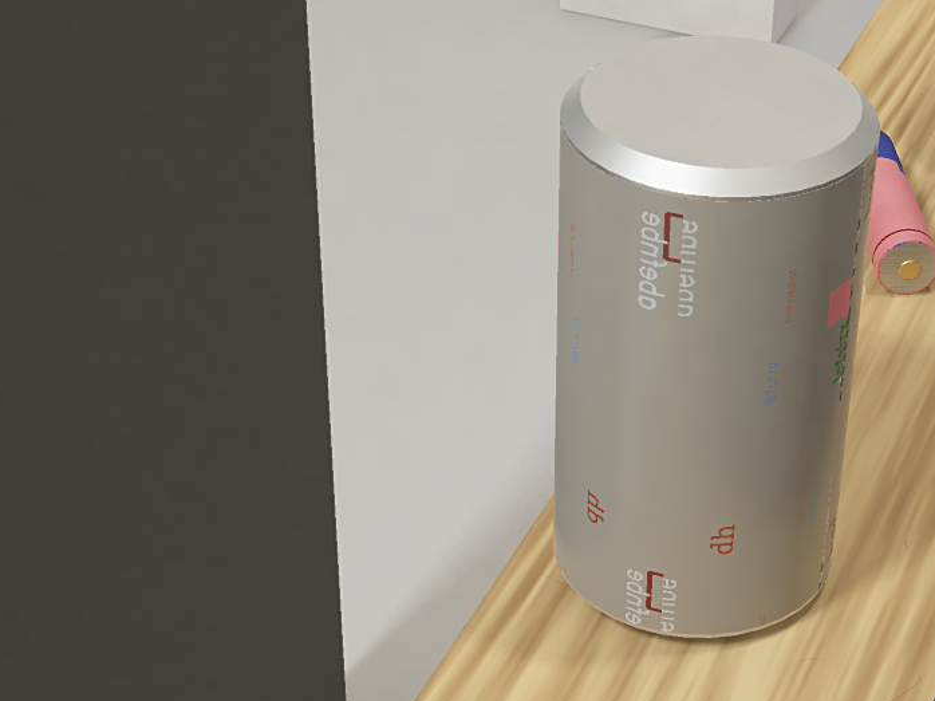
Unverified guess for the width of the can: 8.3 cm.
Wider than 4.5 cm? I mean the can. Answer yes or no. Yes
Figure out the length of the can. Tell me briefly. Roughly 13.3 cm at its longest.
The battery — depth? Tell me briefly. Depth: 60.7 cm.
